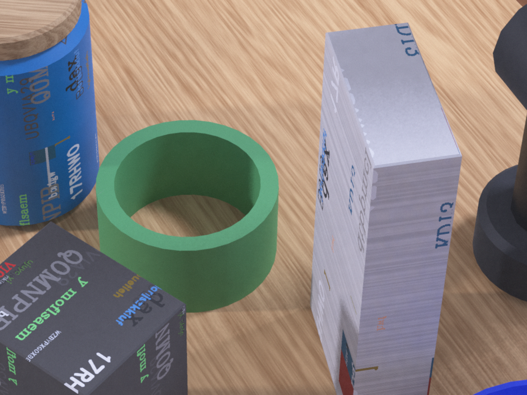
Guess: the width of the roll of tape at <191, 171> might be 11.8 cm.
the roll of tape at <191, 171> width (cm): 9.3
